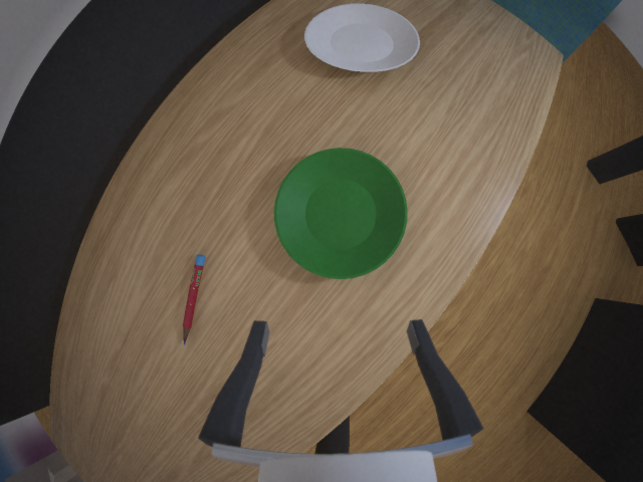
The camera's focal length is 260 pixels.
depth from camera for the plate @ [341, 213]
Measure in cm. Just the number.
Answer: 29.4
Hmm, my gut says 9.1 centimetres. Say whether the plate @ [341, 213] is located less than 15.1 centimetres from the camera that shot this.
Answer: No
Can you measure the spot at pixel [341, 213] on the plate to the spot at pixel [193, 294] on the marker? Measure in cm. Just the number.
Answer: 21.5
